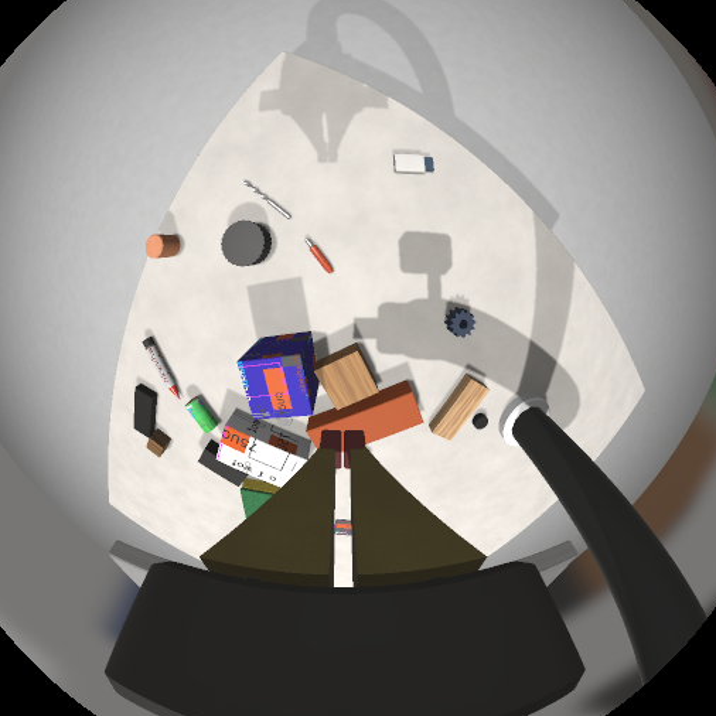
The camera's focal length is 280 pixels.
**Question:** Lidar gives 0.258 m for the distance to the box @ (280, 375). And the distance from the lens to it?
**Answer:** 0.258 m

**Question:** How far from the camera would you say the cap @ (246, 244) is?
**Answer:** 0.26 m

